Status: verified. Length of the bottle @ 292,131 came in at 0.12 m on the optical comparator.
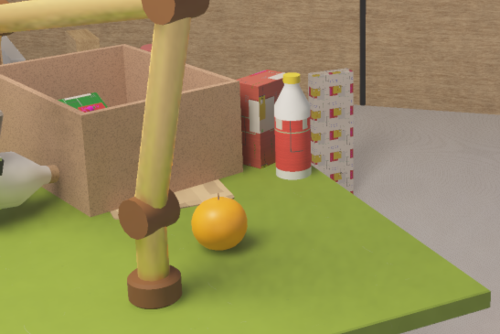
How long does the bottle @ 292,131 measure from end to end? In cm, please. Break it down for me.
True size = 12.0 cm (given)
Answer: 12.0 cm
